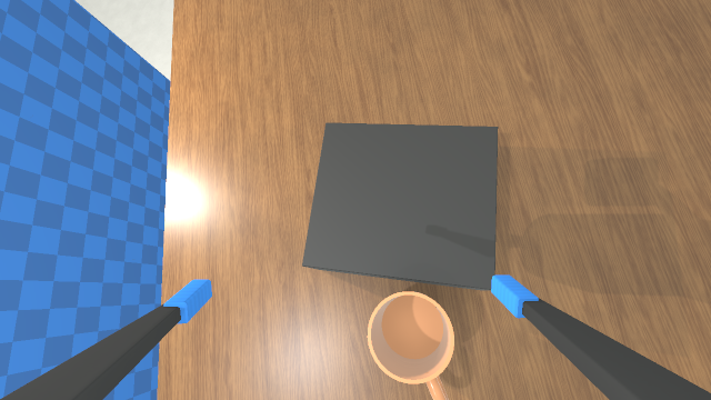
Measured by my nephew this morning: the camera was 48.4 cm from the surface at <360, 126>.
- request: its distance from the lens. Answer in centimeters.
48.4 cm

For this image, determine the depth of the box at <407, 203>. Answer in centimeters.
about 43.8 cm

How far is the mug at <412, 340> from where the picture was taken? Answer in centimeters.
about 46.1 cm

